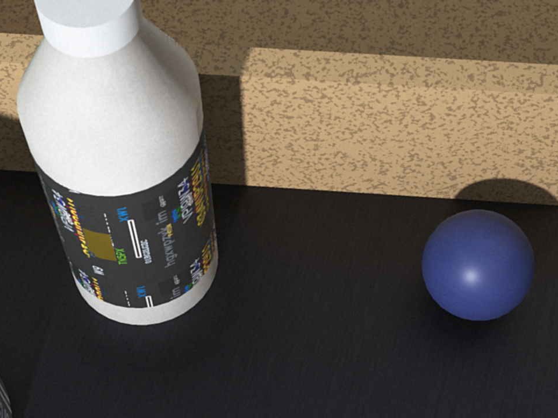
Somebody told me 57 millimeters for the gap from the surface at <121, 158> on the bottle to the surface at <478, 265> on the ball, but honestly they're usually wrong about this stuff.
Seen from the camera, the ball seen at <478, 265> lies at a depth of 414 millimeters.
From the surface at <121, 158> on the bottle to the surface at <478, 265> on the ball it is 143 millimeters.
